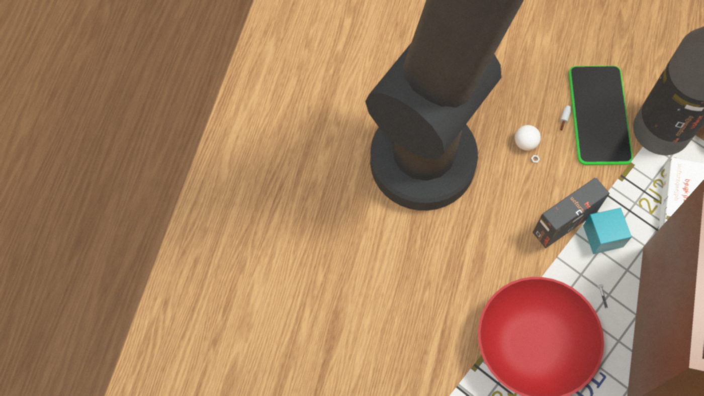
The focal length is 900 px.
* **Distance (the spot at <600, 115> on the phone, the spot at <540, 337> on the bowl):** 31.3 centimetres
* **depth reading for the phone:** 119.1 centimetres
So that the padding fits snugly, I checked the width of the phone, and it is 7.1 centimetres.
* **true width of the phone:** 7.1 centimetres
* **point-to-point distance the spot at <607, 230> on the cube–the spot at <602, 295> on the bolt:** 7.8 centimetres
